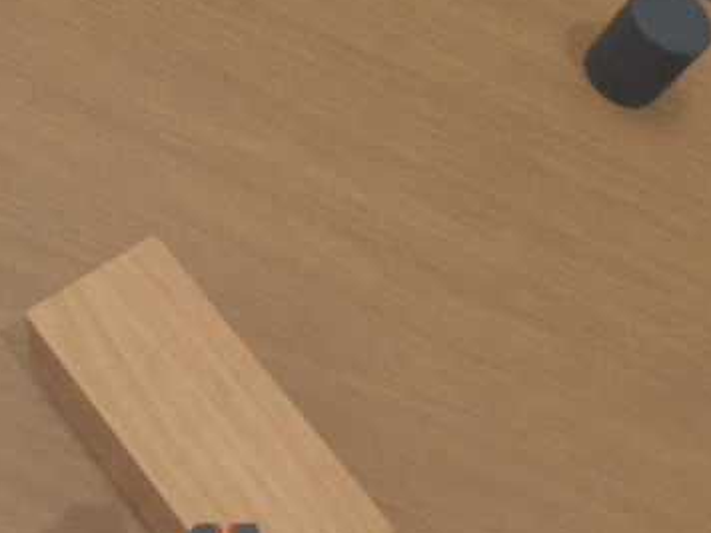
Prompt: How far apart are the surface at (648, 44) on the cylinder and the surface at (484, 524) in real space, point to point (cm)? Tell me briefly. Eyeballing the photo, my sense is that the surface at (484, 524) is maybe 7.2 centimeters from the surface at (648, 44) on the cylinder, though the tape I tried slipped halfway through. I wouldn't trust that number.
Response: About 14.2 centimeters apart.

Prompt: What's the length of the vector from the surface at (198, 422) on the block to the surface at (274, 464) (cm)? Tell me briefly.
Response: Somewhere around 1.6 centimeters.

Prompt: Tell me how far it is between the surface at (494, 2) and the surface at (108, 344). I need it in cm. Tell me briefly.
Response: 17.6 centimeters

